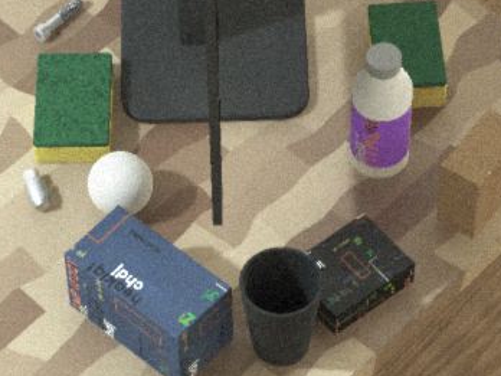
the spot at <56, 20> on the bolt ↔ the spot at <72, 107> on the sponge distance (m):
0.12
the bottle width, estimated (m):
0.05
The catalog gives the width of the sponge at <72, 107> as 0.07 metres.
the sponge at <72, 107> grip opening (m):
0.07
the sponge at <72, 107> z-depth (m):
2.42
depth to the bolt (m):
2.51
